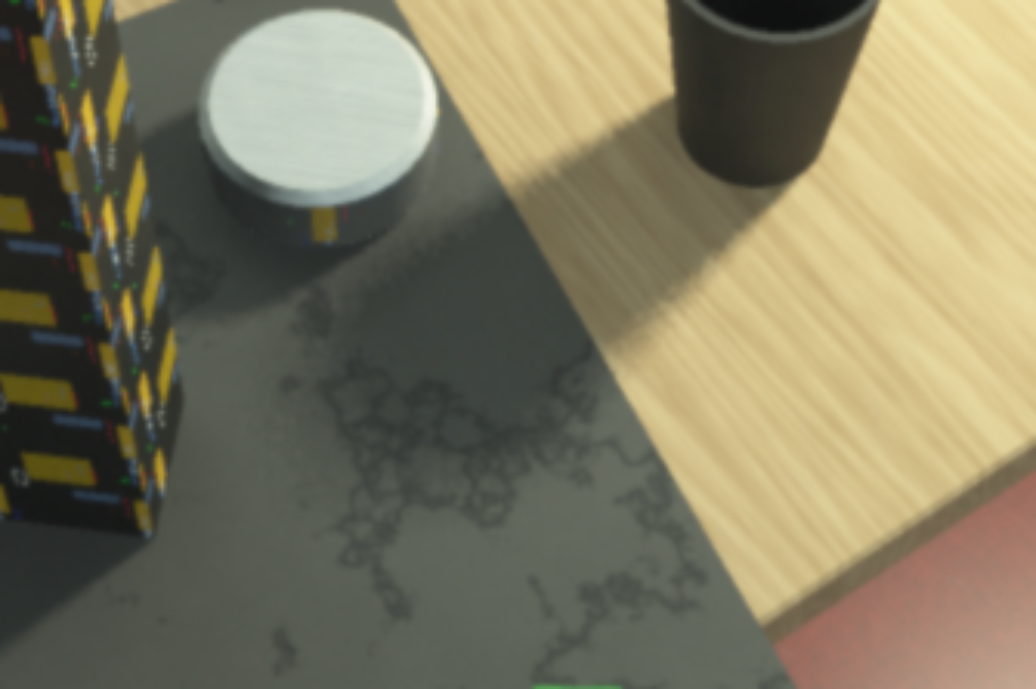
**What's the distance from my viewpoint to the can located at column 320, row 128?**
96.7 cm

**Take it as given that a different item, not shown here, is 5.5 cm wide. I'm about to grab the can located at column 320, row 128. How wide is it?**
8.2 cm

